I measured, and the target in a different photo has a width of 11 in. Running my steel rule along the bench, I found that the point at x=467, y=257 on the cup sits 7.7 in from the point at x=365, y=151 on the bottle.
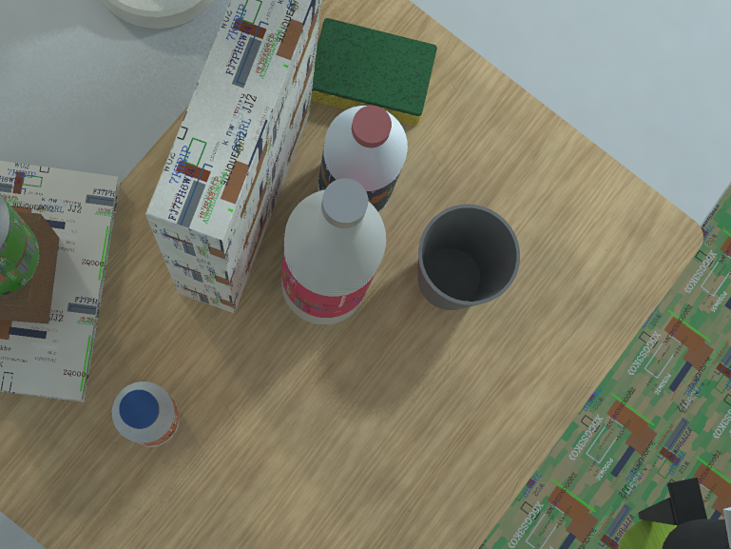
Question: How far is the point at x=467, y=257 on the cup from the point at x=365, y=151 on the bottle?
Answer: 7.7 in

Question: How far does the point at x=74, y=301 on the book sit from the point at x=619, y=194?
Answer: 19.7 in

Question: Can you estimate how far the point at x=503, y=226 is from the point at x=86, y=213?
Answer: 14.3 in

